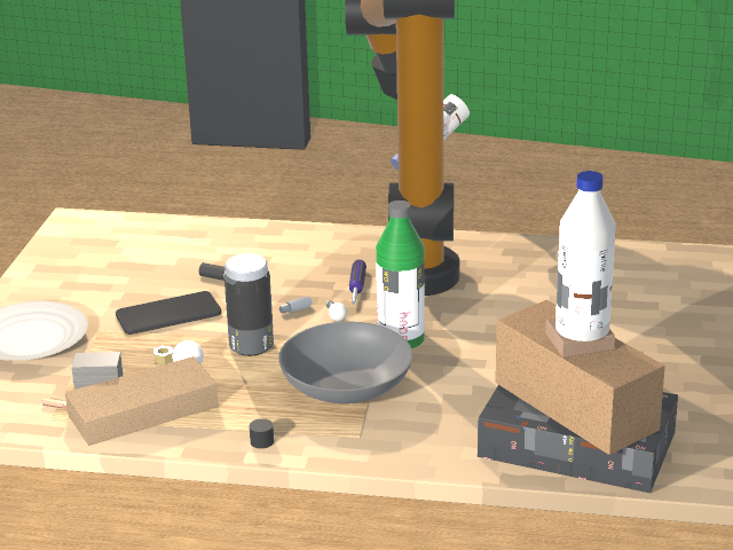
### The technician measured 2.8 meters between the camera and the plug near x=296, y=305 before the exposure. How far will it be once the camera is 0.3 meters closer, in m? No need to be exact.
2.5 meters.

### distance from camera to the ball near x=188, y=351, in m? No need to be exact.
2.6 meters.

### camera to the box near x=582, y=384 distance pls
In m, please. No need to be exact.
2.3 meters.

